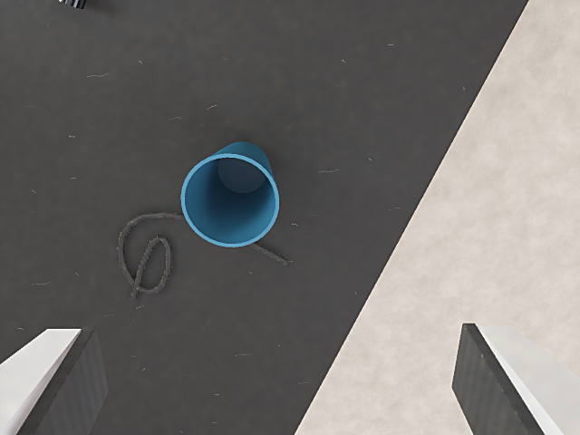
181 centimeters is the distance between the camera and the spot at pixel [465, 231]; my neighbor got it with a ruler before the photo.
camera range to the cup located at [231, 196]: 65 centimeters
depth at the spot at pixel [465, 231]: 181 centimeters
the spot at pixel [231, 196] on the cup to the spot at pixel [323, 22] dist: 25 centimeters
